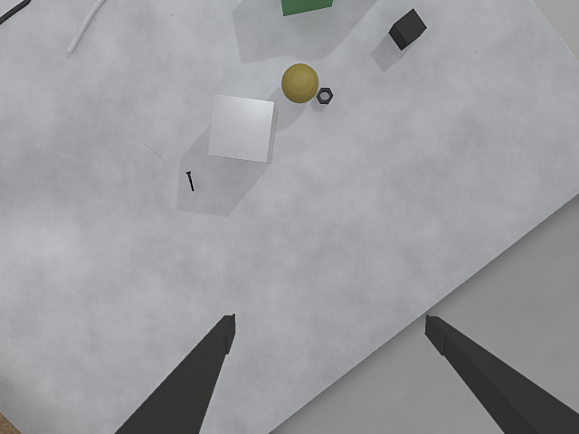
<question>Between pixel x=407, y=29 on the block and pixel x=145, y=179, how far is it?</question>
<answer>0.329 m or so.</answer>
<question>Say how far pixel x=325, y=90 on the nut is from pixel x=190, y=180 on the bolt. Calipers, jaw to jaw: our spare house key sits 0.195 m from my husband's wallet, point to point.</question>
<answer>Straight line: 0.182 m.</answer>
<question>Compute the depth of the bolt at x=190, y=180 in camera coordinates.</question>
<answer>Depth: 0.414 m.</answer>
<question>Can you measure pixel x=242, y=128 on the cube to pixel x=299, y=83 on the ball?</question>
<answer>Somewhere around 0.075 m.</answer>
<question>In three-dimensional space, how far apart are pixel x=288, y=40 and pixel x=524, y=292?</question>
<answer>That's roughly 0.355 m.</answer>
